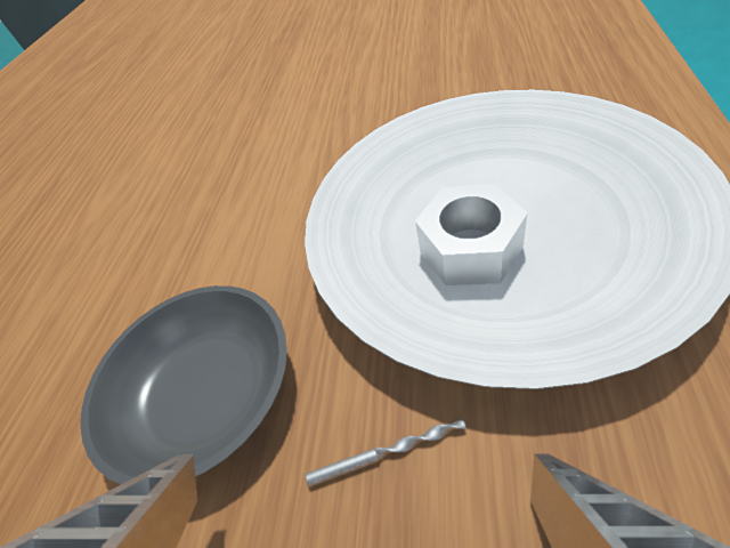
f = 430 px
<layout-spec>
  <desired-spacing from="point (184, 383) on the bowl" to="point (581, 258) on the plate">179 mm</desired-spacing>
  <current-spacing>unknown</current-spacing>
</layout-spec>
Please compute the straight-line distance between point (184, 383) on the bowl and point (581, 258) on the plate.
171 mm.
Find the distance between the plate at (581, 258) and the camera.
177 mm.
